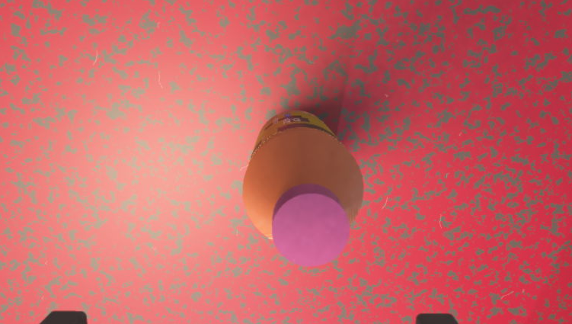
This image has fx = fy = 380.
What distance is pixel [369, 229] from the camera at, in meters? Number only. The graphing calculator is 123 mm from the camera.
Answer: 0.316
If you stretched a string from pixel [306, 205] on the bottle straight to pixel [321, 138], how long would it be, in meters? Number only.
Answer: 0.05
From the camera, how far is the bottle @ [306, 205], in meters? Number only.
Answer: 0.142
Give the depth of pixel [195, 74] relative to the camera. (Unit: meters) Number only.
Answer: 0.284
